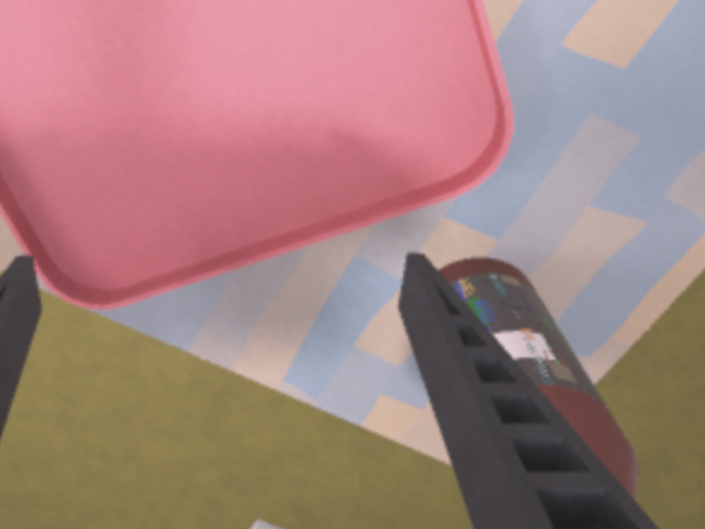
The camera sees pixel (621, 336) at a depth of 14.1 inches.
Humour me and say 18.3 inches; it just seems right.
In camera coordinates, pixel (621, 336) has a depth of 14.1 inches.
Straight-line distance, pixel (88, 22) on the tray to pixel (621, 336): 11.2 inches.
